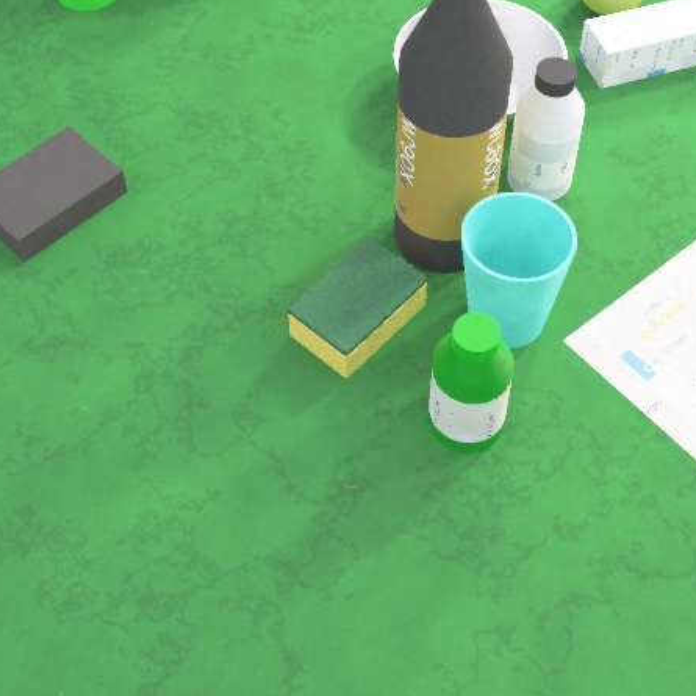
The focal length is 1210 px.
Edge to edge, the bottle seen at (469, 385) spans 49mm.
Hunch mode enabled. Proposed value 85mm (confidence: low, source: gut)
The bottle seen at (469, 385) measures 49mm across.
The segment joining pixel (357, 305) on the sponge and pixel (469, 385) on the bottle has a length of 127mm.
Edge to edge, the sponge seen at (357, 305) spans 64mm.
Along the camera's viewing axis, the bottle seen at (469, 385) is 764mm out.
